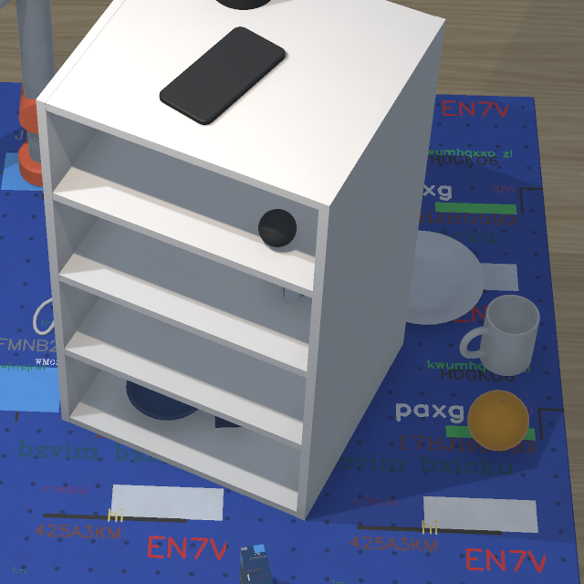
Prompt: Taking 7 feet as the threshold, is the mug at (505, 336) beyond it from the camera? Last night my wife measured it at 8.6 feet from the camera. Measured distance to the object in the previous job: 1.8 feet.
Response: yep

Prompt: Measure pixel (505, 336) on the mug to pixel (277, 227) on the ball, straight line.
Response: 1.8 feet

